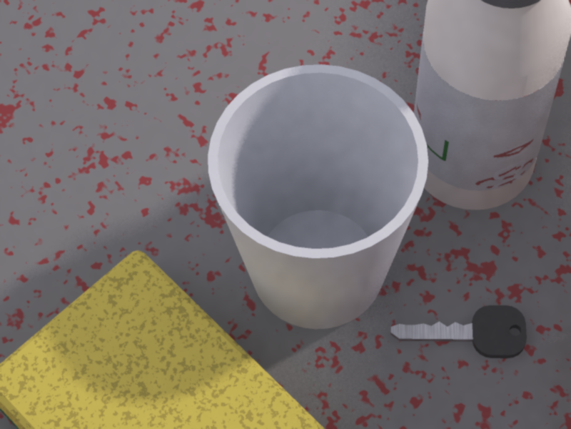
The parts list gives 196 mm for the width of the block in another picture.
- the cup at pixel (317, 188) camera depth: 518 mm
